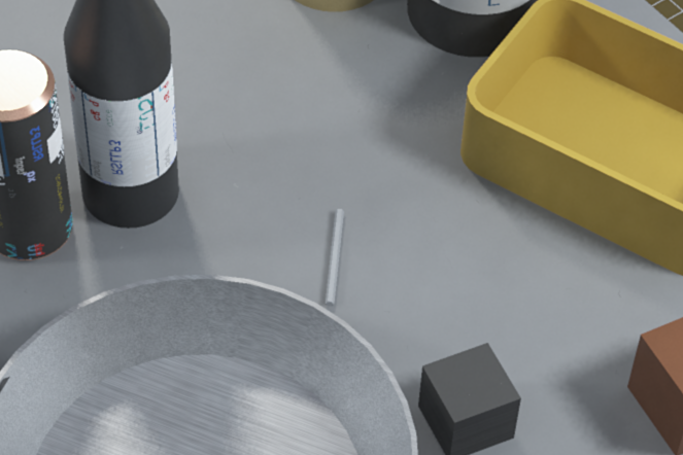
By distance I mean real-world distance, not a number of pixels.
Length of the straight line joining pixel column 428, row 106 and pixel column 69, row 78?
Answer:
0.256 m
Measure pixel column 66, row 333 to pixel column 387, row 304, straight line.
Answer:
0.194 m
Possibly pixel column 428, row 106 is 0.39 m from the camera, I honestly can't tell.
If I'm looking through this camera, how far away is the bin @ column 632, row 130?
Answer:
1.263 m
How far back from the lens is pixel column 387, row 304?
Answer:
1.177 m
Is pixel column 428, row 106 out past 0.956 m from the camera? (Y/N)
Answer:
Y
